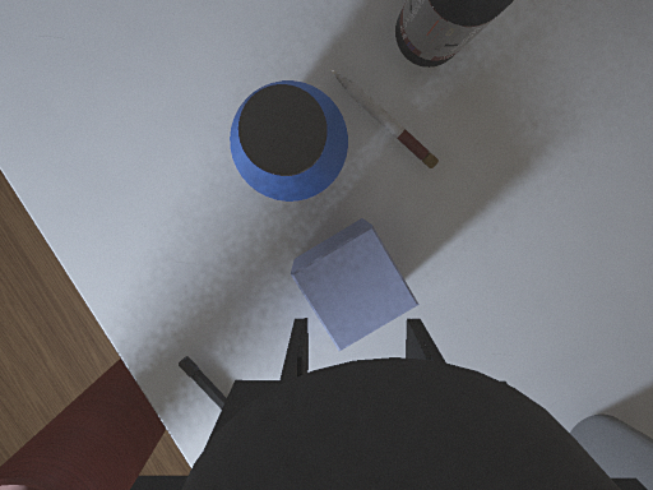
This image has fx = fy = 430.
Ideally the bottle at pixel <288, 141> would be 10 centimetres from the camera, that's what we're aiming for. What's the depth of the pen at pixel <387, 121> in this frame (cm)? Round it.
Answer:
27
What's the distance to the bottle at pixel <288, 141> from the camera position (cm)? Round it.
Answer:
15
